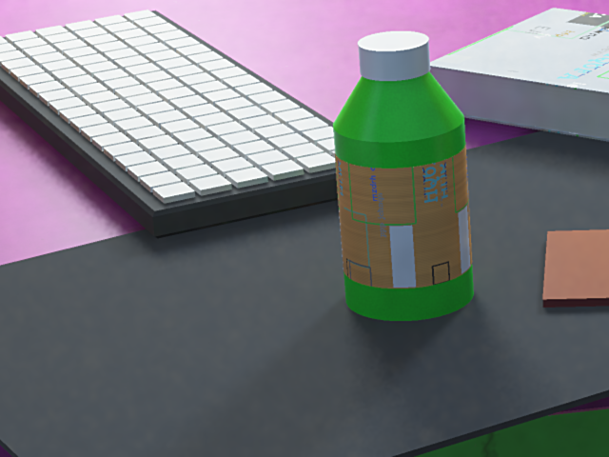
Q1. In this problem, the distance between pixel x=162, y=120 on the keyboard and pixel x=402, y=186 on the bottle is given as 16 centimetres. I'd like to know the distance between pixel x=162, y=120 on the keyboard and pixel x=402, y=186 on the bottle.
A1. 16 centimetres.

